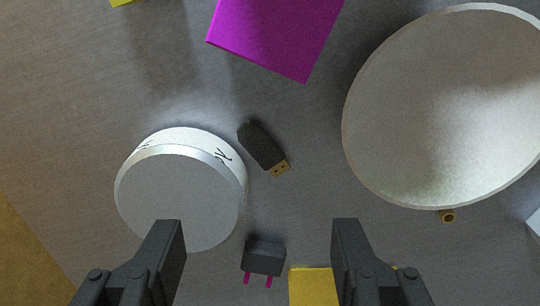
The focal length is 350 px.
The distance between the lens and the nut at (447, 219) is 25.8 centimetres.
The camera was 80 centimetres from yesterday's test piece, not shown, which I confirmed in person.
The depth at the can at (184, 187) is 21.3 centimetres.
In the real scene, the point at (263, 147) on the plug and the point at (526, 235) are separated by 21.5 centimetres, point to point.
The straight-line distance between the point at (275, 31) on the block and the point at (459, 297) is 27.9 centimetres.
